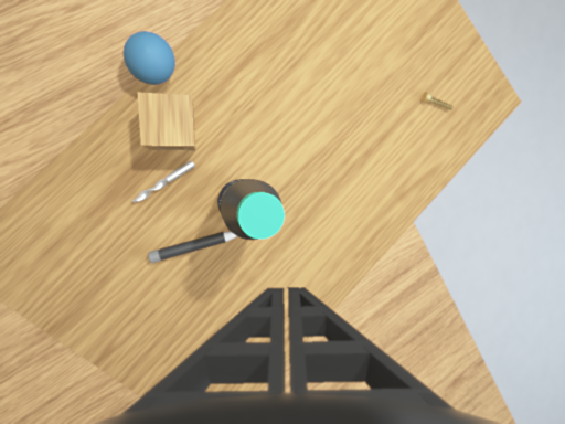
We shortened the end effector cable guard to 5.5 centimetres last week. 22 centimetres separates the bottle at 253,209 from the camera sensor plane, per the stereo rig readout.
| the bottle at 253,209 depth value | 22 centimetres. |
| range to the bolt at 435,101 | 41 centimetres. |
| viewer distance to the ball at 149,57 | 28.8 centimetres. |
